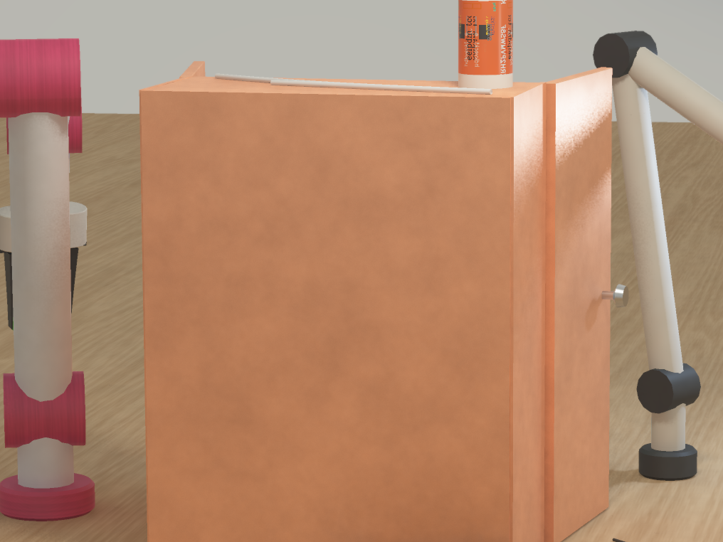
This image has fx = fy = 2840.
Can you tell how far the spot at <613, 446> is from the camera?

about 3.73 m

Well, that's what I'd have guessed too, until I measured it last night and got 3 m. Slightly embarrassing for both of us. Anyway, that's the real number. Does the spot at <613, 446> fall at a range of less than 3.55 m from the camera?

yes

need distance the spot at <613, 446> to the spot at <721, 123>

about 0.42 m

